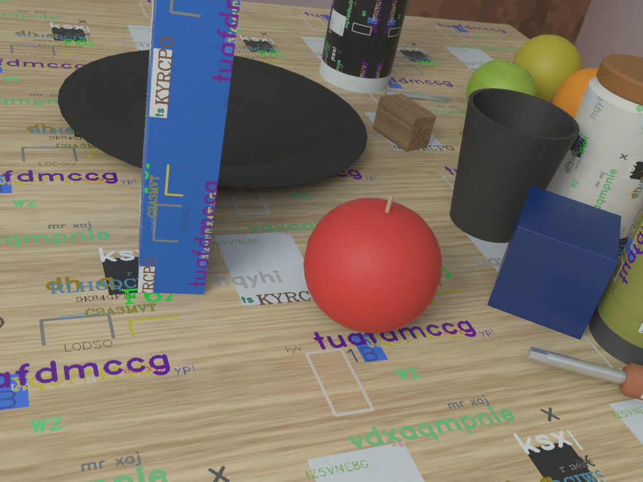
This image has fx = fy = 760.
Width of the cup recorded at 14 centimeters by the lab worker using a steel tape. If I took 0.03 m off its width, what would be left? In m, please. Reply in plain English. Going by the figure you gave, it's 0.11 m.
